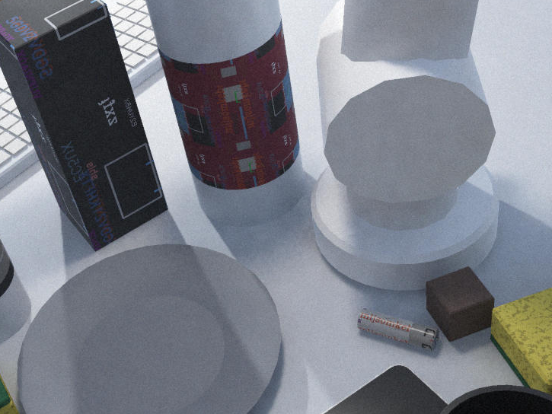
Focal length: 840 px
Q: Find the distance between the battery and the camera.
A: Depth: 54.4 centimetres.
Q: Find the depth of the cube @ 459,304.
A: Its depth is about 52.7 centimetres.
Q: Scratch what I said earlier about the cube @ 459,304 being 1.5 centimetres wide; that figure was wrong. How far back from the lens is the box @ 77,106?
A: The camera is 59.3 centimetres from the box @ 77,106.
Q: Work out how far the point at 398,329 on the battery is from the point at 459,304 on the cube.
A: Close to 4.2 centimetres.
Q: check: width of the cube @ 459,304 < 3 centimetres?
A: No.
